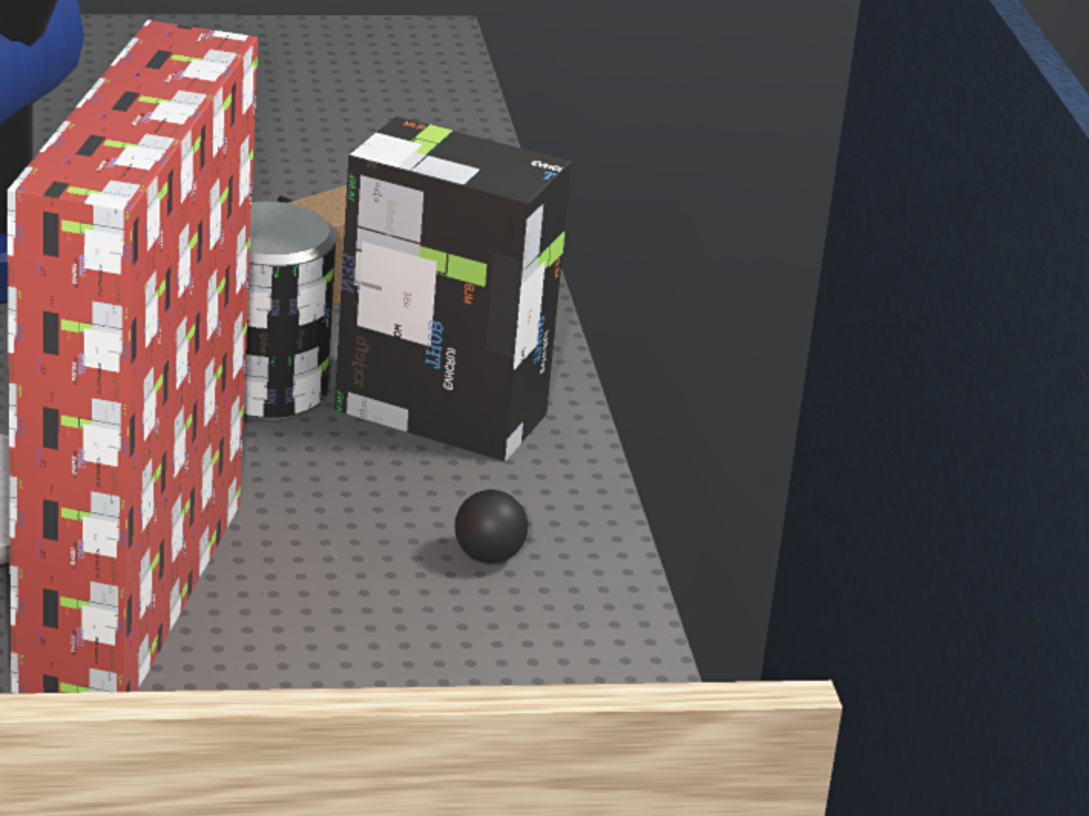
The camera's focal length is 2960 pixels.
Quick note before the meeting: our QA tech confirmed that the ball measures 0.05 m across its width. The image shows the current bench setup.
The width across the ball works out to 0.05 m.
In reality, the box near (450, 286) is 0.16 m wide.
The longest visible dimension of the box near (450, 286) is 0.23 m.
